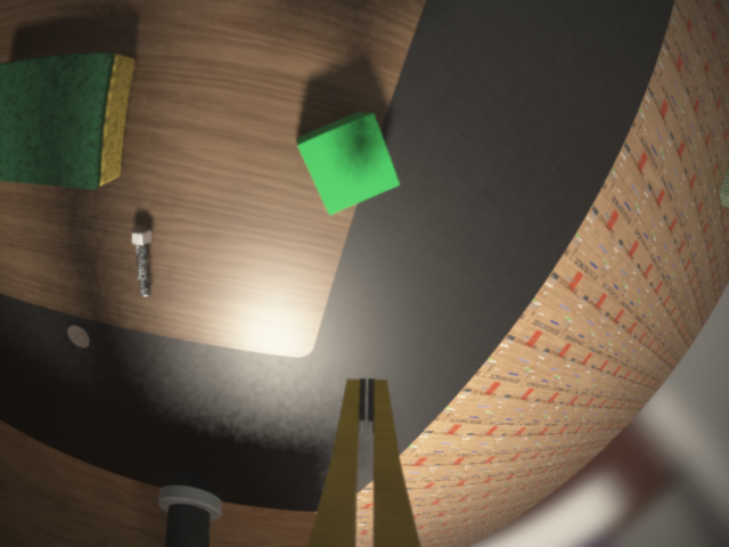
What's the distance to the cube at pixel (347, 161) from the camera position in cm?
around 14.4 centimeters
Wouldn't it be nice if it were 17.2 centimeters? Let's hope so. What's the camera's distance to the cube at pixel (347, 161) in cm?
around 14.4 centimeters
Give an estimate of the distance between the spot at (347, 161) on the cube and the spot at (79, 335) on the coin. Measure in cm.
around 24.6 centimeters
